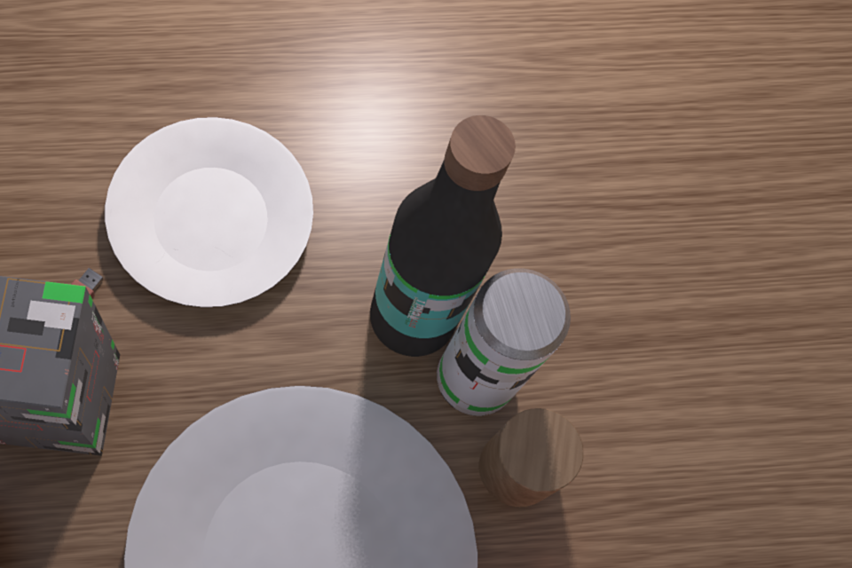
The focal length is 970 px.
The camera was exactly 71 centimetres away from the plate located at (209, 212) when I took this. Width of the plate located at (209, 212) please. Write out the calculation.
Depth = 71.0 cm (your figure)
Edge pixels: (105, 217), (312, 207)
Size in pixels = √((312 - 105)² + (217 - 207)²) = 207 px
Real size = depth × size in pixels / focal length = 71.0 × 207 / 970 = 15.2 cm
